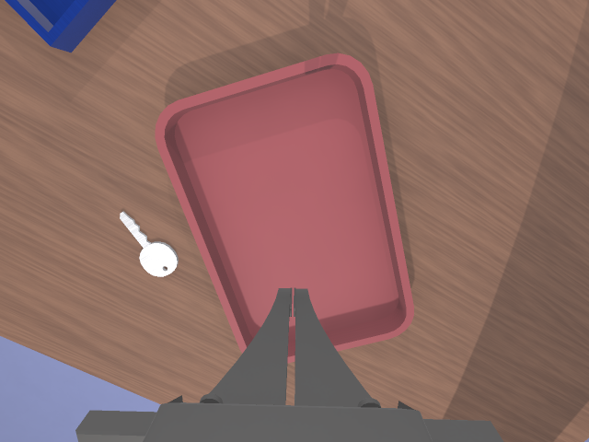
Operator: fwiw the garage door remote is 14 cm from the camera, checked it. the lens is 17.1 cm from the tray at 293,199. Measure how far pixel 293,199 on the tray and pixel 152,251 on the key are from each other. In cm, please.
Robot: 8.7
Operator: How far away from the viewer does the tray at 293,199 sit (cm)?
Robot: 17.1
